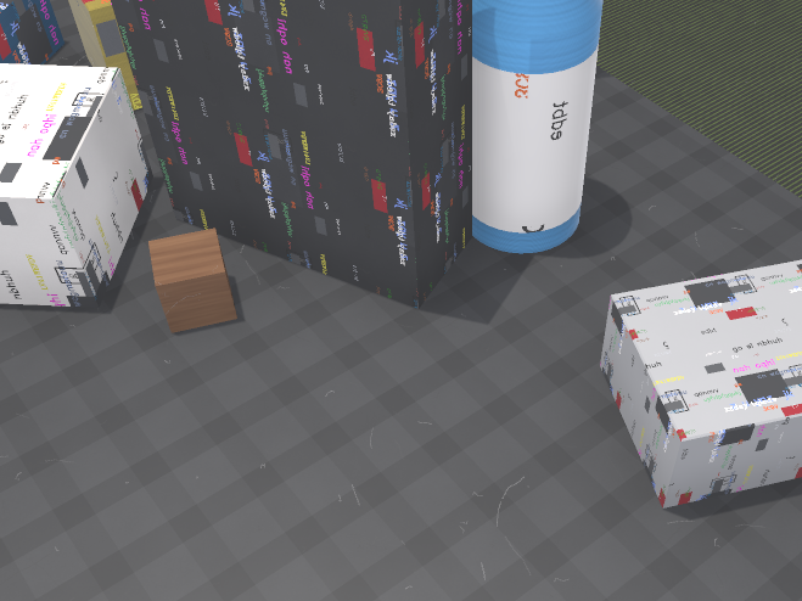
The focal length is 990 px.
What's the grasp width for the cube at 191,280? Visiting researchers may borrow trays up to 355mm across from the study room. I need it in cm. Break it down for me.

Distance ≈ 47.7 cm
Opposite edges: (155, 288), (225, 272)
Span in the image = sqrt((225 - 155)^2 + (288 - 272)^2) = 72 px
True span = distance * span in the image / focal length = 47.7 * 72 / 990 = 3.5 cm
